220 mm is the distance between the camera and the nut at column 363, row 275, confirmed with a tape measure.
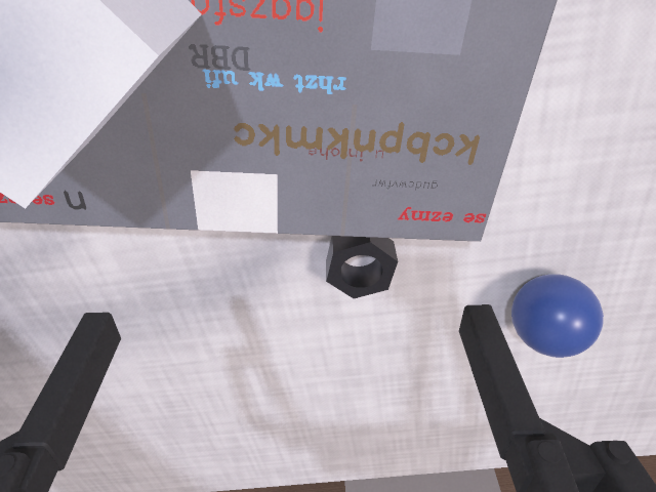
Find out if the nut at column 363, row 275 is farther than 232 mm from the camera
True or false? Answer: False.
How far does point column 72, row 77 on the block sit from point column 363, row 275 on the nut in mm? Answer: It comes to 151 mm.
